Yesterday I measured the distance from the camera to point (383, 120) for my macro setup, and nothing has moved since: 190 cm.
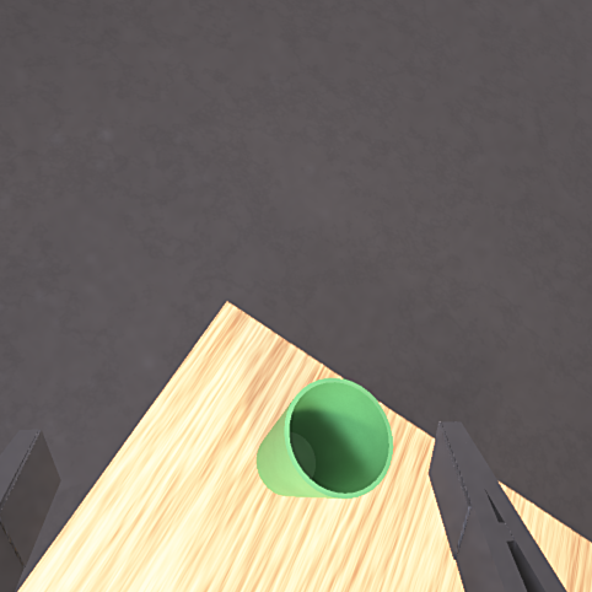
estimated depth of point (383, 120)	190 cm.
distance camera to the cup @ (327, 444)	47 cm.
